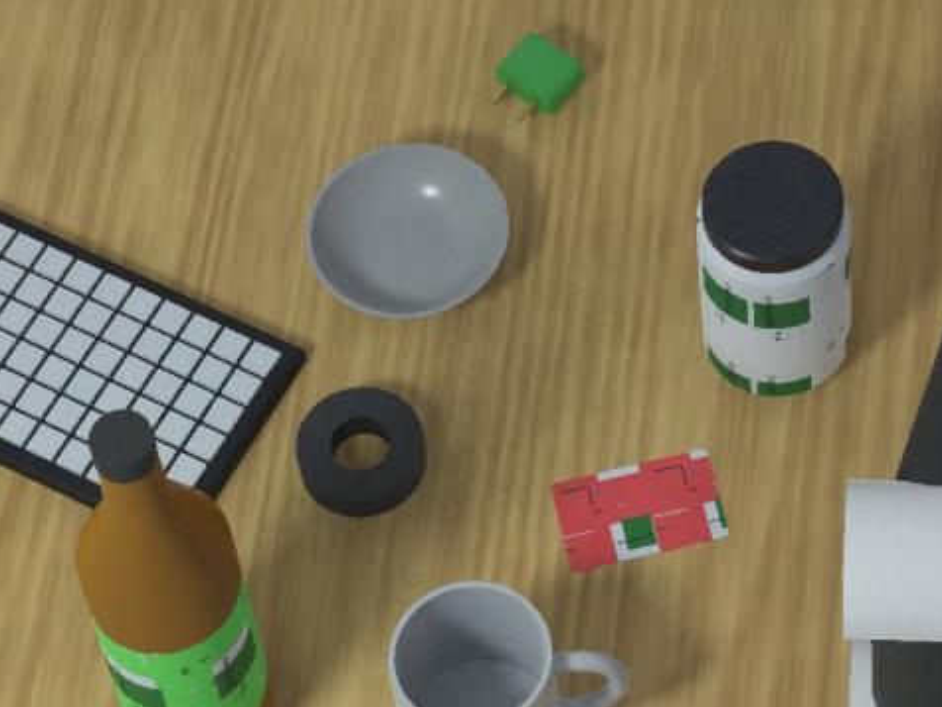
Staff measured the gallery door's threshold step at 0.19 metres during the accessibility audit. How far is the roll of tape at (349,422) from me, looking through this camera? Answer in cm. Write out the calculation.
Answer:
Actual size: about 6.7 cm
Endpoints: (300, 466), (424, 437)
Size in pixels = sqrt((424 - 300)^2 + (466 - 437)^2) = 127 px
Focal length: about 4380 px
Depth = focal length * actual size / size in pixels = 4380 * 6.7 / 127 = 231.1 cm
